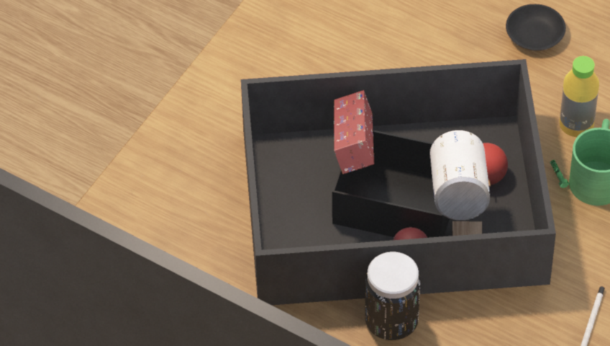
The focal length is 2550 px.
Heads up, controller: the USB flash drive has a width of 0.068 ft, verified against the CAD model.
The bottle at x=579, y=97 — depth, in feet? 11.7 ft
